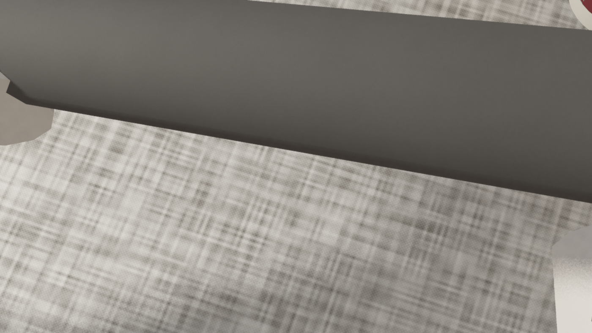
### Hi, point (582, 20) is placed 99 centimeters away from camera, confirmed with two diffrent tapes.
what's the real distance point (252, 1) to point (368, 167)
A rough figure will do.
37 centimeters

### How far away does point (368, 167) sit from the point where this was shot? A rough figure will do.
Depth: 93 centimeters.

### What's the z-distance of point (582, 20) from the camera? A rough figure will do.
The depth is 99 centimeters.

